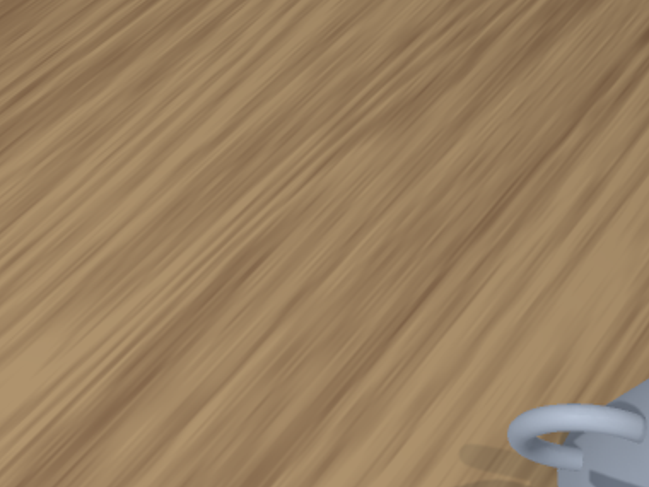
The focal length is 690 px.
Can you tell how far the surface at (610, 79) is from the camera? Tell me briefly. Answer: Maybe 43.4 centimetres.
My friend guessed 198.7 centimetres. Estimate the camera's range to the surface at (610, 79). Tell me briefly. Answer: The depth is 43.4 centimetres.
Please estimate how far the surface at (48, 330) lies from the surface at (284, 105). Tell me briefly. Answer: Just about 18.5 centimetres.
